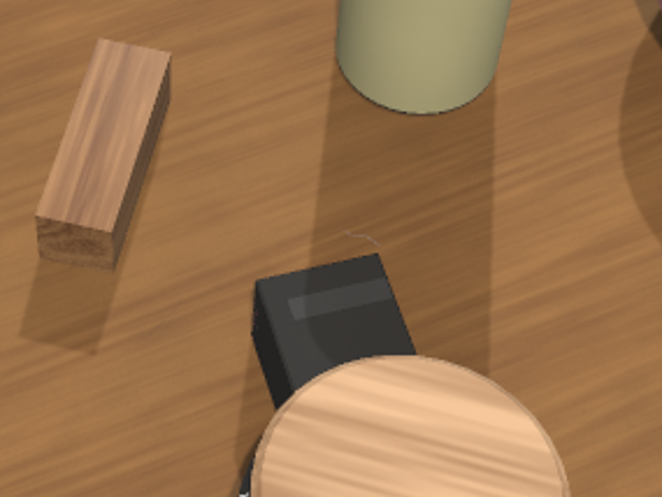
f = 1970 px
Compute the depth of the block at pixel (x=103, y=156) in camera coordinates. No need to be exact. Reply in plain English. 60 centimetres or so.
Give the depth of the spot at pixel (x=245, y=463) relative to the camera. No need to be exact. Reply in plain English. I'd estimate 57 centimetres.
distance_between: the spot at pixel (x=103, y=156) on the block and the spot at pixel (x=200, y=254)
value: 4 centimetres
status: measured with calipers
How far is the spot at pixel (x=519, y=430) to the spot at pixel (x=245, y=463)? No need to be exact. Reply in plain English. 15 centimetres
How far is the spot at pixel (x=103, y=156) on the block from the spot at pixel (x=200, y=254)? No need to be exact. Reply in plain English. 4 centimetres
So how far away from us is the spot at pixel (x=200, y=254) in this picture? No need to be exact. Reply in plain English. 56 centimetres.
